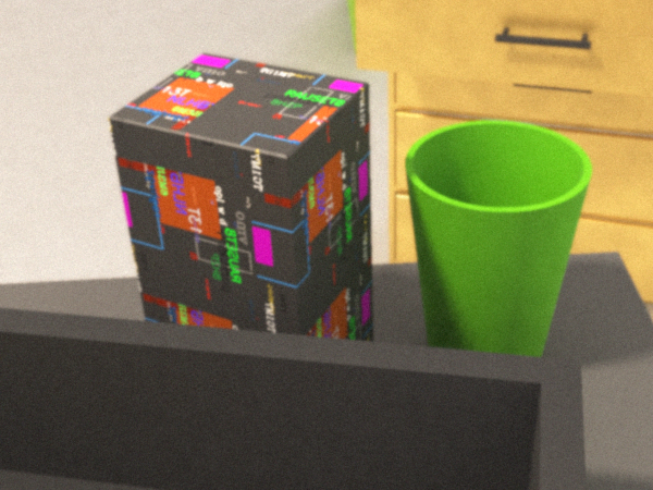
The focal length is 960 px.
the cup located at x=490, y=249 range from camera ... 363 millimeters
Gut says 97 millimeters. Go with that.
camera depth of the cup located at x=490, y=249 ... 363 millimeters
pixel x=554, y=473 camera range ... 271 millimeters
